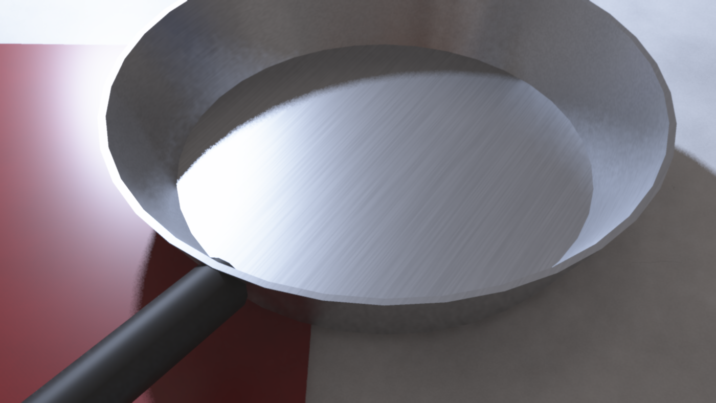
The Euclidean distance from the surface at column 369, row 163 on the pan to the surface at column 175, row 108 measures 9.4 cm.
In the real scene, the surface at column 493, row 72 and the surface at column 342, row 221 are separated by 12.9 cm, point to point.
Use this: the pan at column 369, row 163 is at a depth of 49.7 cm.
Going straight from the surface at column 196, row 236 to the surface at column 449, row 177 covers 12.5 cm.
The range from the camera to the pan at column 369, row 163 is 49.7 cm.
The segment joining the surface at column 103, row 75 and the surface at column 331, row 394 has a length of 25 cm.
